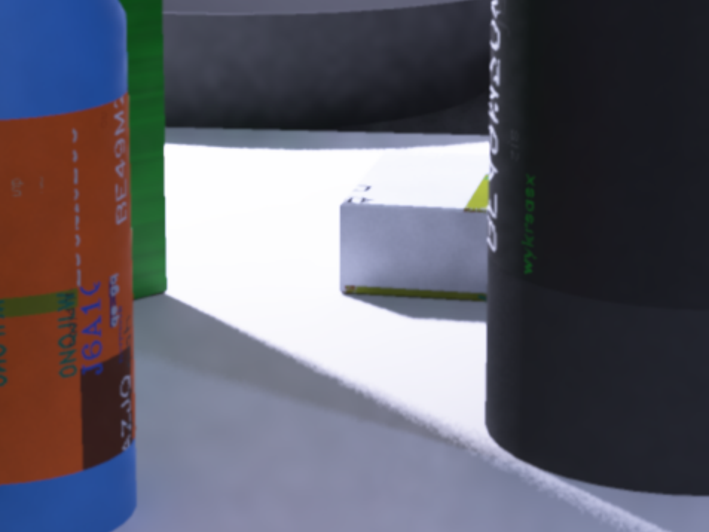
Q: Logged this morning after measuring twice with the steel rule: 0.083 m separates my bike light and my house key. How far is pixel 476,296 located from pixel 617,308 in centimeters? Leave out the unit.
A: 14.2
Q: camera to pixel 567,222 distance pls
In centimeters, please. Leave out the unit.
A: 48.4
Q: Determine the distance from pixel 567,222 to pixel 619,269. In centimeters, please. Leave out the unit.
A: 1.5
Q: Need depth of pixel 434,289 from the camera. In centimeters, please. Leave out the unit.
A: 62.3
